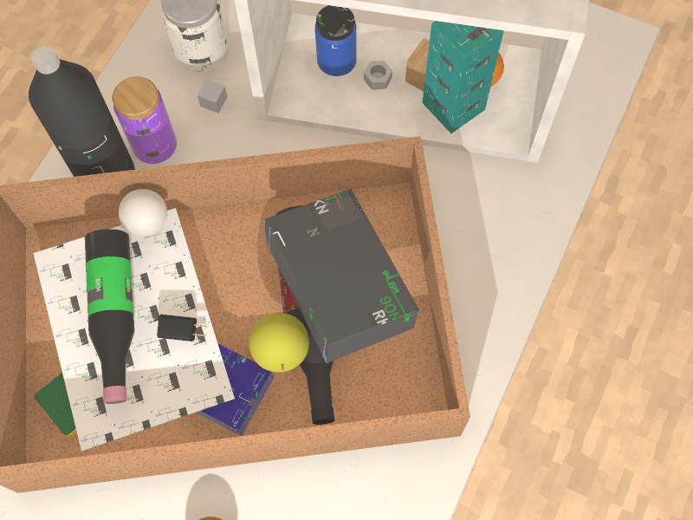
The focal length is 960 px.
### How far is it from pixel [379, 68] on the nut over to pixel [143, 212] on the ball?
Approximately 0.44 meters

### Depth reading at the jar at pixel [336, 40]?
Approximately 1.41 meters

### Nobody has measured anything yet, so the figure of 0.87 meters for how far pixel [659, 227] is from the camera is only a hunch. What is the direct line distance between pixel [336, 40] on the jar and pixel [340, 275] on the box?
Approximately 0.38 meters

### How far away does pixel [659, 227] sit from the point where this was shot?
Approximately 2.1 meters

